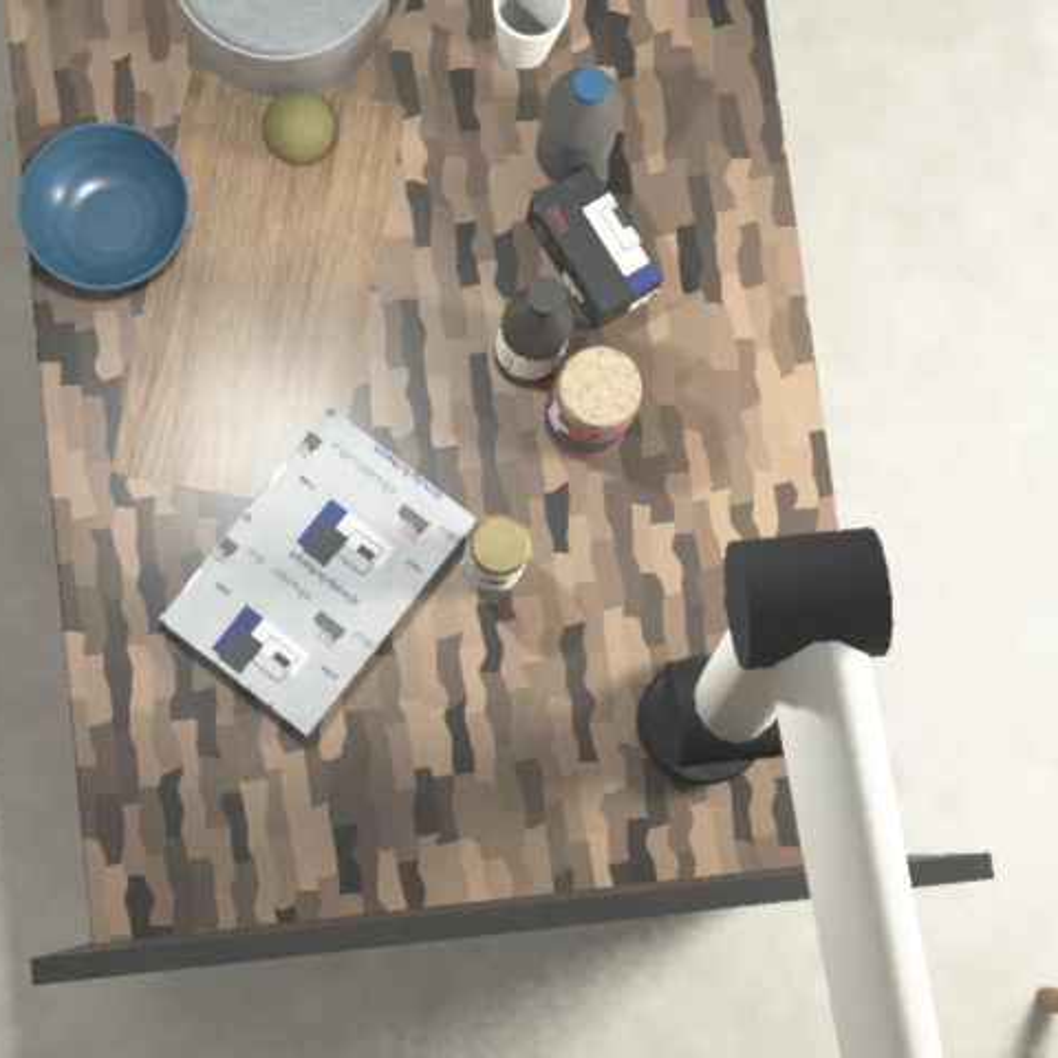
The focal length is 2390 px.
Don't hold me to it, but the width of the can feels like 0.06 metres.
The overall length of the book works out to 0.24 metres.
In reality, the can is 0.05 metres wide.
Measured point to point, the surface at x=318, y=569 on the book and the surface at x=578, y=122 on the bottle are 0.45 metres apart.
